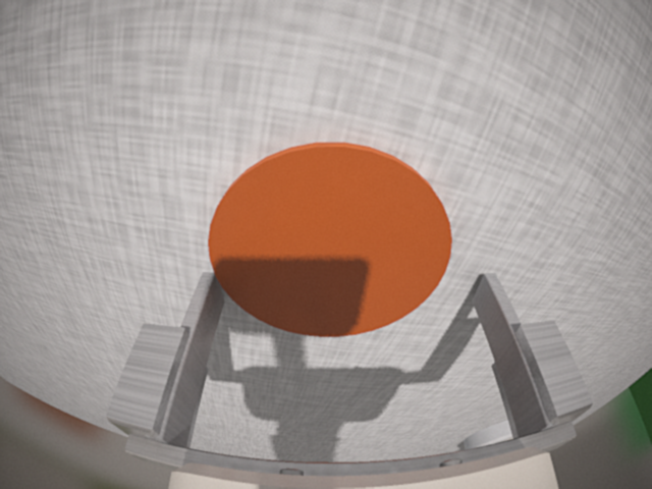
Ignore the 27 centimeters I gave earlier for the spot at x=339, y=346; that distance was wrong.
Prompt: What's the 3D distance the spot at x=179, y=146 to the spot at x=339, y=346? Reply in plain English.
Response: 11.3 centimeters

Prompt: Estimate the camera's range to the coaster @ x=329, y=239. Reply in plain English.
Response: Close to 9.9 centimeters.

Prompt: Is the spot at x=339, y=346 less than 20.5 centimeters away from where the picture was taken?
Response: Yep.

